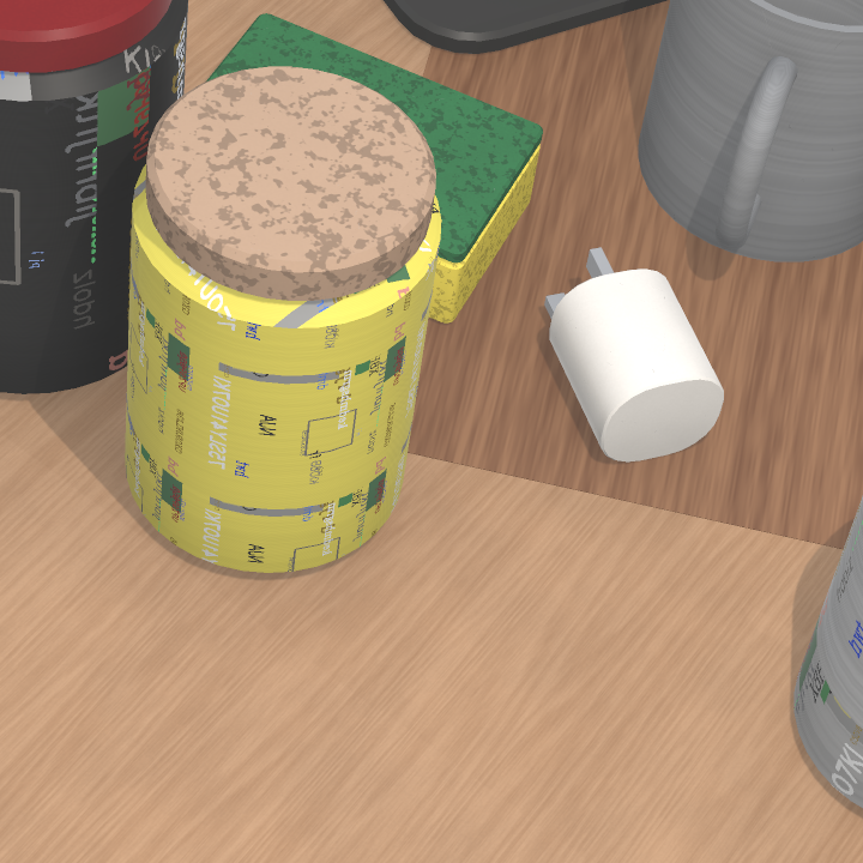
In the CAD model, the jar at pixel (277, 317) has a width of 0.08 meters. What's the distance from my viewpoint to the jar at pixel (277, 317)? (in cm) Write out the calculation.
Real size ≈ 8.0 cm (from the question)
Edge pixels: (130, 315), (427, 324)
Size in the image = √((427 - 130)² + (324 - 315)²) = 297 px
Focal length ≈ 2740 px
Depth = focal length × real size / size in the image = 2740 × 8.0 / 297 = 73.8 cm
